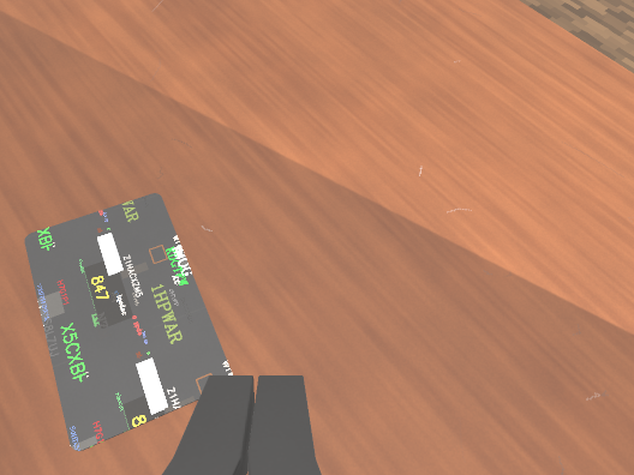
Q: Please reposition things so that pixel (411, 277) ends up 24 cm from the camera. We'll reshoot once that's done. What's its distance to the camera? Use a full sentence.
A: The z-distance from the camera to pixel (411, 277) is 20.8 cm.
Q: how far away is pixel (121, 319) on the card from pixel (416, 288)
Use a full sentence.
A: A string stretched from pixel (121, 319) on the card to pixel (416, 288) would measure 10.8 cm.
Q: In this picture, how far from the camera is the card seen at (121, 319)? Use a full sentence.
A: The distance between the lens and the card seen at (121, 319) is 18.9 cm.
